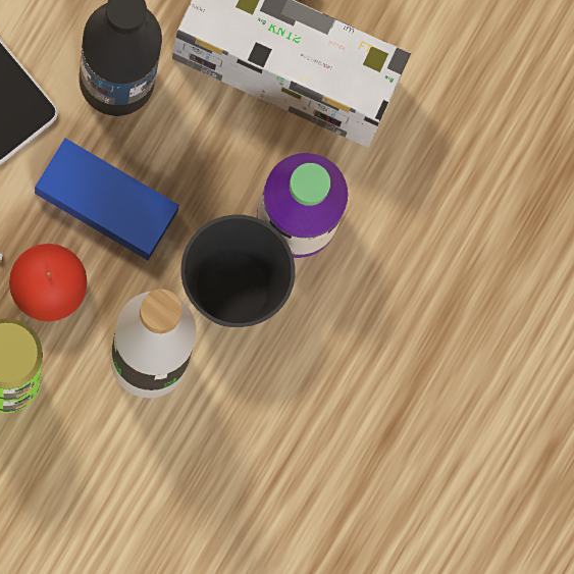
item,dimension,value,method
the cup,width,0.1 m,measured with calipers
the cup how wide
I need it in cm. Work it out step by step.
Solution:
True size = 10.0 cm, as given
So the width is 10.0 cm.
